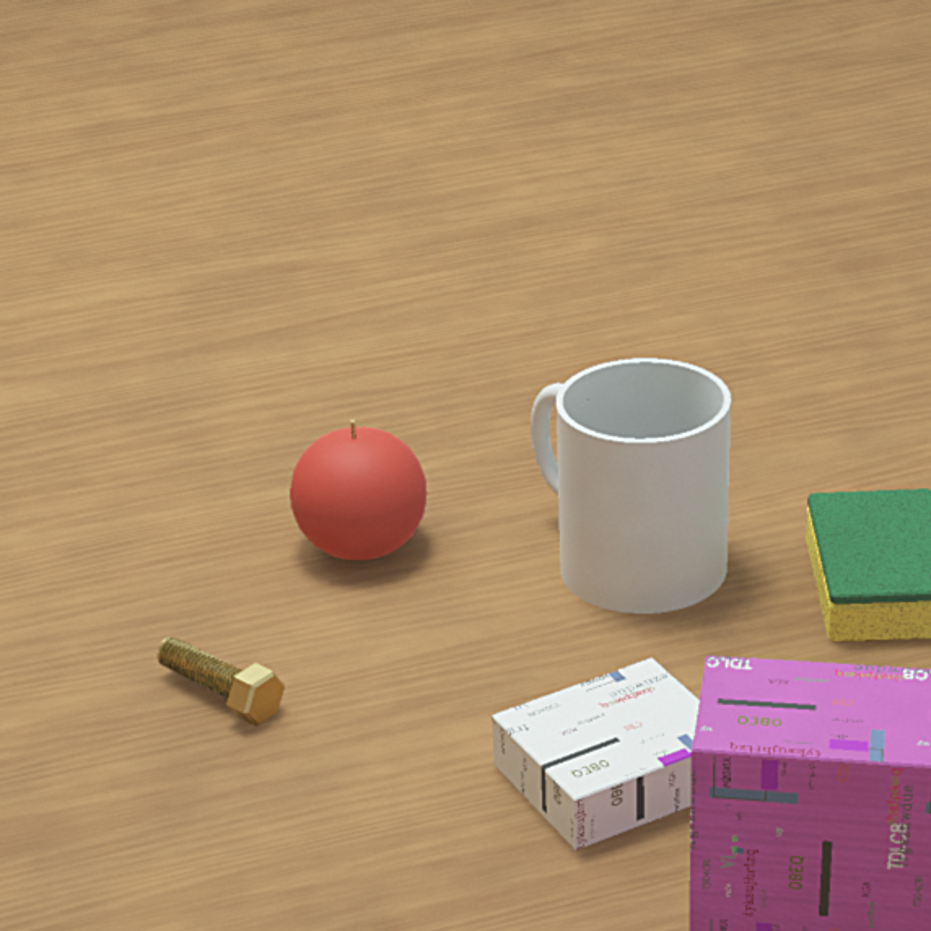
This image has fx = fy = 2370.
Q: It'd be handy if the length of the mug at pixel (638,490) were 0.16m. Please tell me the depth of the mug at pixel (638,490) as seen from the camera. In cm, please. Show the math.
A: Actual size ≈ 13.3 cm
Opposite edges: (630, 360), (630, 612)
Apparent size = 612 − 360 = 252 px
Distance from the camera = focal length × actual size / apparent size = 2370 × 13.3 / 252 = 125.1 cm
